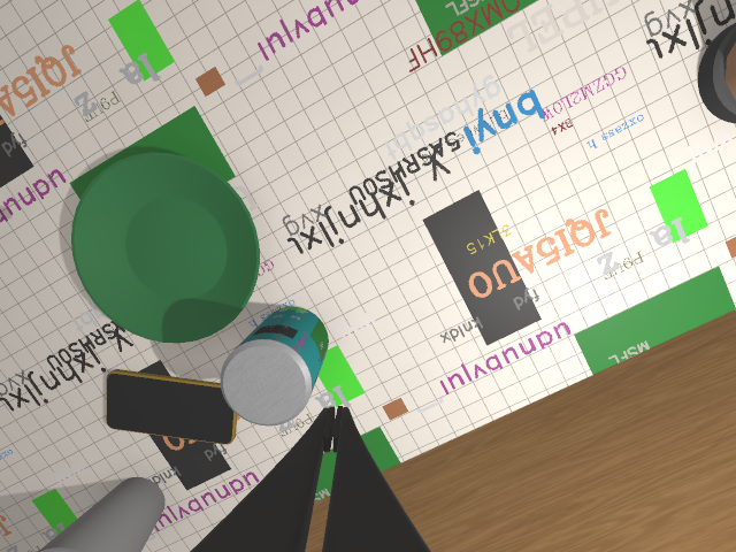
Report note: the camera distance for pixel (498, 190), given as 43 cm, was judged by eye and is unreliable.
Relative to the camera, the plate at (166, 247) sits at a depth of 40.4 cm.
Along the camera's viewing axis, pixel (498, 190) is 38.6 cm out.
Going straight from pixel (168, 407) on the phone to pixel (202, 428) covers 4.4 cm.
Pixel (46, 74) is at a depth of 38.2 cm.
